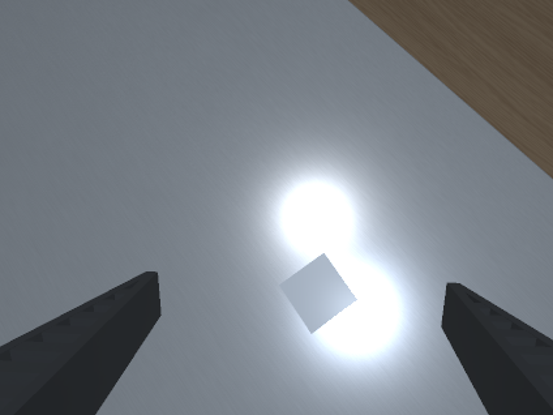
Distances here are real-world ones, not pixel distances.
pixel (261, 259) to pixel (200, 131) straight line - 129 mm
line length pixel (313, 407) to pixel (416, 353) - 87 mm
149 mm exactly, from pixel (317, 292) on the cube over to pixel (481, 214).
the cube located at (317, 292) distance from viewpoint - 243 mm
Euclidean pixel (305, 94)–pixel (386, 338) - 213 mm
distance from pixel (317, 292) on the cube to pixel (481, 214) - 149 mm
